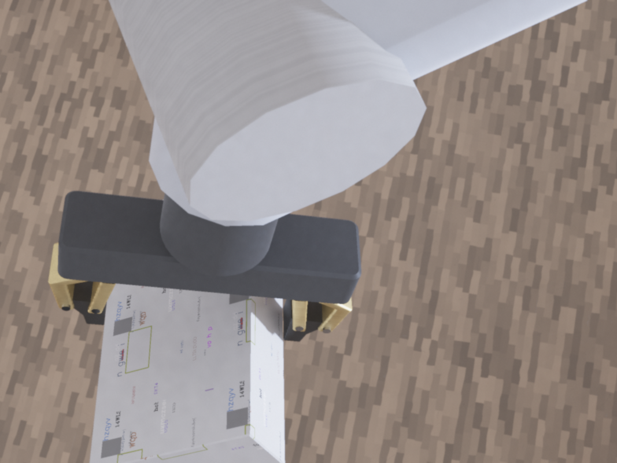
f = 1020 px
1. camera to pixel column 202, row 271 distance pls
47.8 cm.
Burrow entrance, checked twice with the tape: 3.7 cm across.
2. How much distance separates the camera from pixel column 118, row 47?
210.9 cm.
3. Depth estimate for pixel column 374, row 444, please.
179.6 cm.
